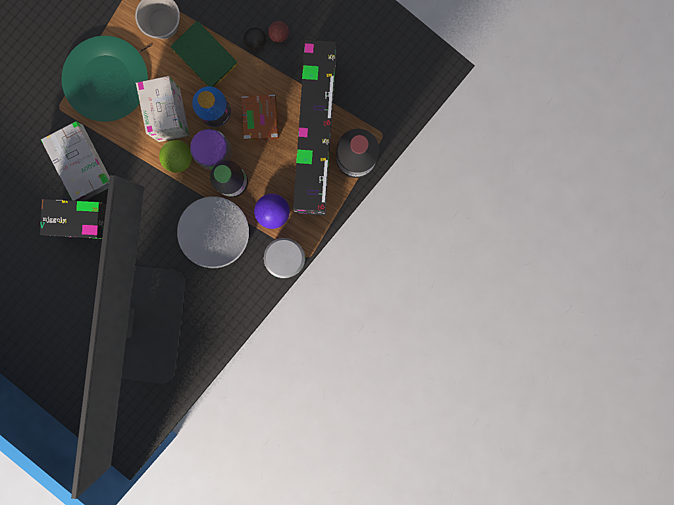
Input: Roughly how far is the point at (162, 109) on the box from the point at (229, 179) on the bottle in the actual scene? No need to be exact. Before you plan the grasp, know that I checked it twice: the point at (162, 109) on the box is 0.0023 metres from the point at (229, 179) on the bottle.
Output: About 0.2 metres, going by the photo. Is 0.0023 metres a typo?
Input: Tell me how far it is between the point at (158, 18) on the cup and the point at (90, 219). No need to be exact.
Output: My estimate is 0.4 metres.
